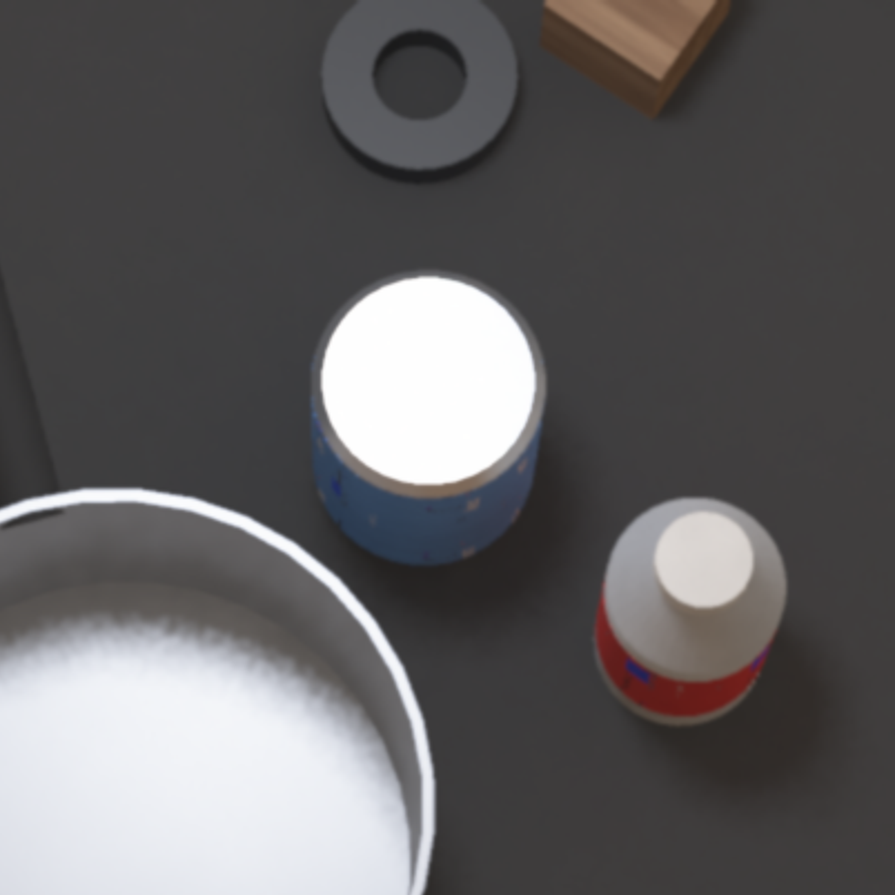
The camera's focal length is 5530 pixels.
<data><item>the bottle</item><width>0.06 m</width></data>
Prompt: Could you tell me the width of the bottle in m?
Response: 0.06 m

